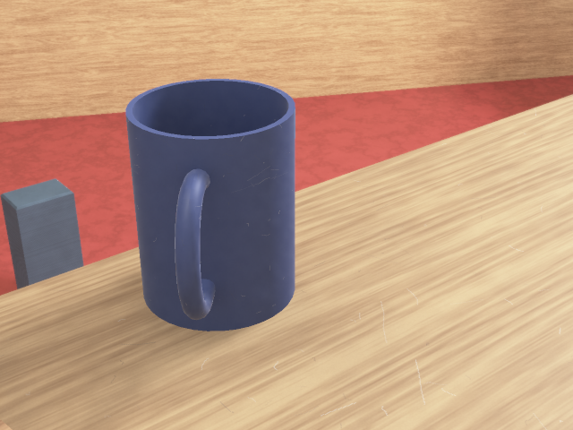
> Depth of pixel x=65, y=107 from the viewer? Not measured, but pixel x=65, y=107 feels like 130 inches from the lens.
107.2 inches.
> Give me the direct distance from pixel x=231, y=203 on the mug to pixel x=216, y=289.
1.7 inches.
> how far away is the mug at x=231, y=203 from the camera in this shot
14.2 inches.
